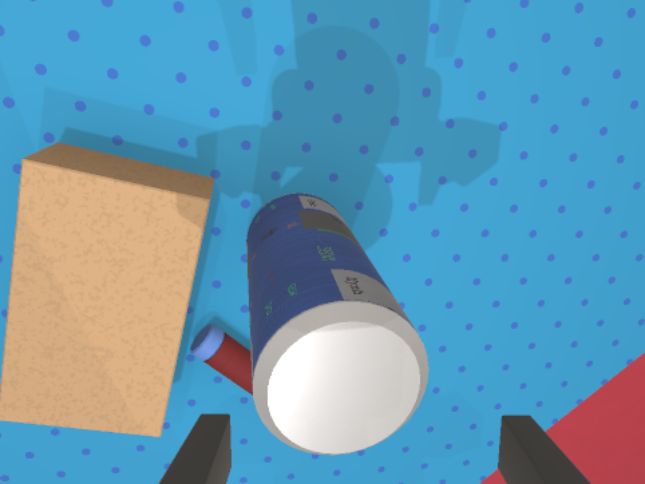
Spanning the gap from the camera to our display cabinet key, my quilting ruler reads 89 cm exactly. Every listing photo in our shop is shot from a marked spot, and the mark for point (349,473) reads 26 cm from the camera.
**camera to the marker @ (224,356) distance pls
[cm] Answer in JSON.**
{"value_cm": 21.1}

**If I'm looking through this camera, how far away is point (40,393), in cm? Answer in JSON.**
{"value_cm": 18.2}

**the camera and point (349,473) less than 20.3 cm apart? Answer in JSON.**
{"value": false}

